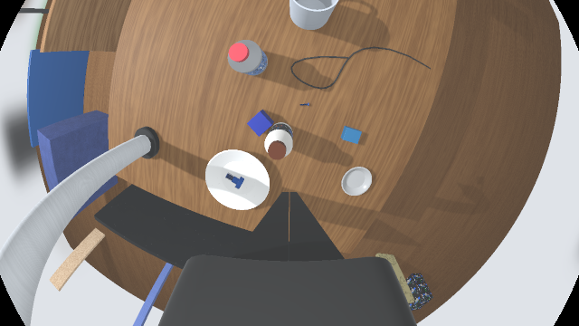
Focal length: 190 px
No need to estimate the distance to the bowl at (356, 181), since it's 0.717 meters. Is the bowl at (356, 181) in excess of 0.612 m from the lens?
yes

